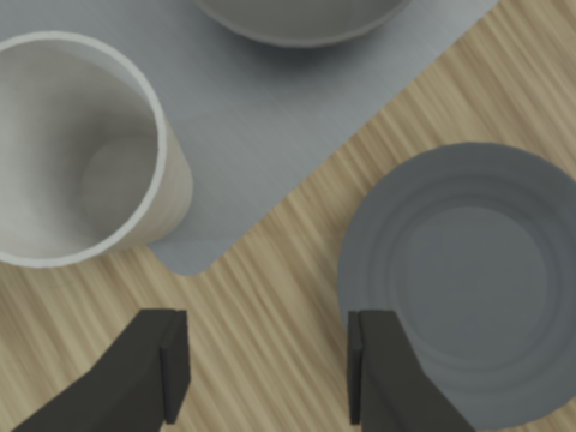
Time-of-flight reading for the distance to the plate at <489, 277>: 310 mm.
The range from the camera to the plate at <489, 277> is 310 mm.
